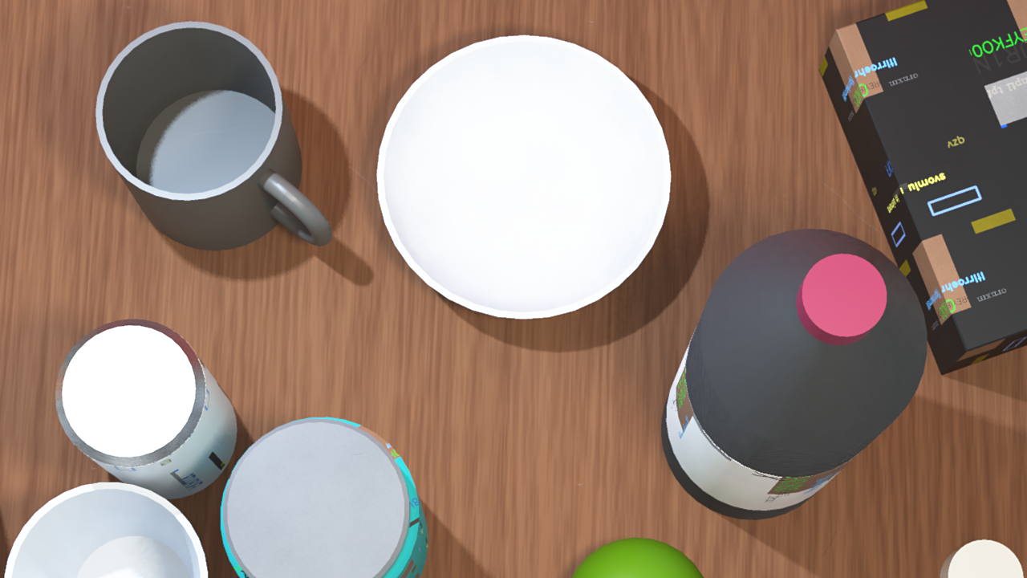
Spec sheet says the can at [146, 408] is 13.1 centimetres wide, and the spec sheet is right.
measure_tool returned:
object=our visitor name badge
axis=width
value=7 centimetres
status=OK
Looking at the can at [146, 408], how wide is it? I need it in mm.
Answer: 131 mm wide.
